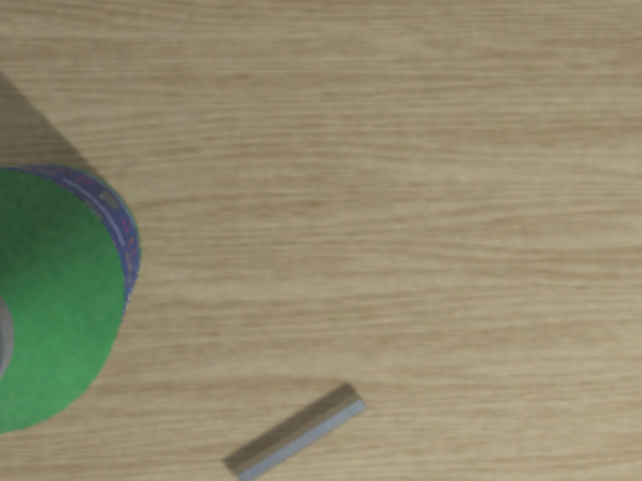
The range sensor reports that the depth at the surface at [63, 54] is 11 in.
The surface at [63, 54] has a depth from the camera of 11 in.
